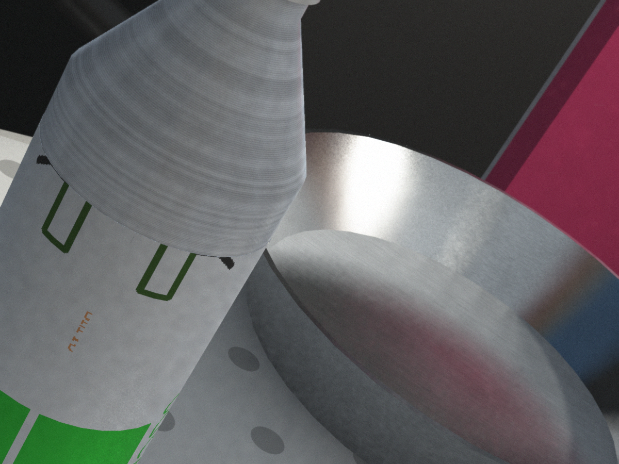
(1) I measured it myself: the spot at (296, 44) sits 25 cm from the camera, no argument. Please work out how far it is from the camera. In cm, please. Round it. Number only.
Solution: 25
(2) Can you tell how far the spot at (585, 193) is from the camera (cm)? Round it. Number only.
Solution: 132
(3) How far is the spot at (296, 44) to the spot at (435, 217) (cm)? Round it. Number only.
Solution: 26
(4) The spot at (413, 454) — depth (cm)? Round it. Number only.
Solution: 36
